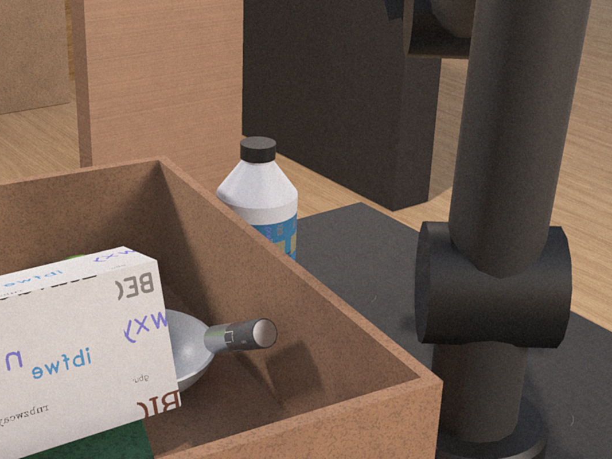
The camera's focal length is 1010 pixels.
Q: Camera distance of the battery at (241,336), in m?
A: I'd say 0.703 m.
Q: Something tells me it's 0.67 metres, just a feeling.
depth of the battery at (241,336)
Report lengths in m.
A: I'd estimate 0.703 m.
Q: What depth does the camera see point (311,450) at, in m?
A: 0.54 m or so.
